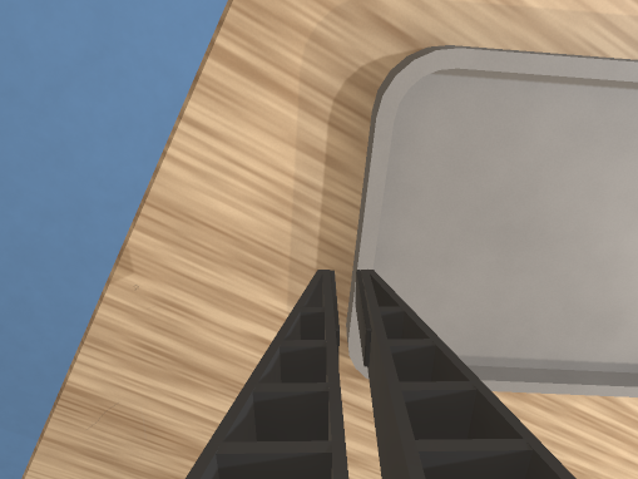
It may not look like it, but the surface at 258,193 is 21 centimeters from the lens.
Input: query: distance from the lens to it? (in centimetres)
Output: 21
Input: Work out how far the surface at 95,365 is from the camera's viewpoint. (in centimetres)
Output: 24.9
